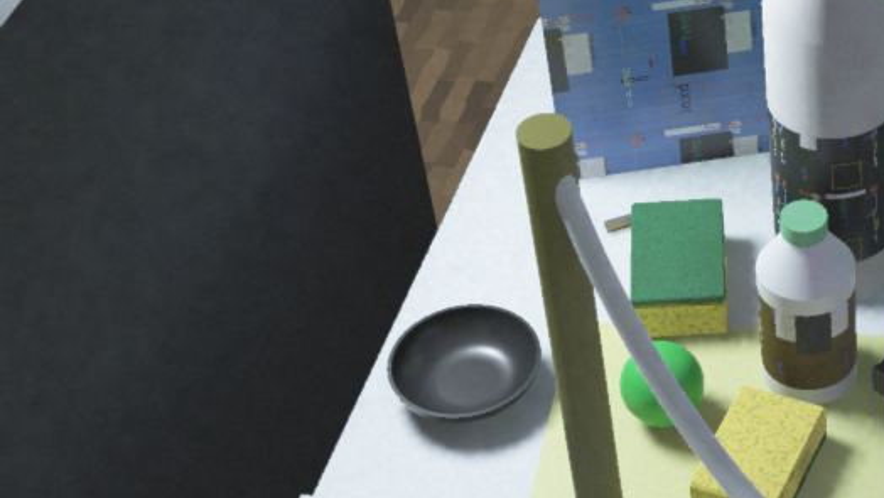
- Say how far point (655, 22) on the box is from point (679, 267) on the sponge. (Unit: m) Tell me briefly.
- Just about 0.18 m.
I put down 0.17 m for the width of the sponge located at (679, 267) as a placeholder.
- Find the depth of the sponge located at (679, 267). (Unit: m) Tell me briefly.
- Looks like 1.4 m.
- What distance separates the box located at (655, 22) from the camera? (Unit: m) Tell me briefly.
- Approximately 1.44 m.
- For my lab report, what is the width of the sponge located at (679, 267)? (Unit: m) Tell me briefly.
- 0.06 m or so.
